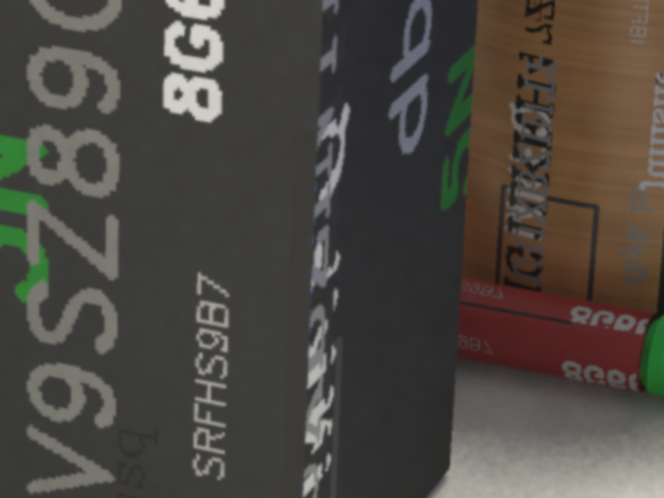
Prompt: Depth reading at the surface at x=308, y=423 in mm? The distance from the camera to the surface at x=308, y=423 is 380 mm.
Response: 380 mm

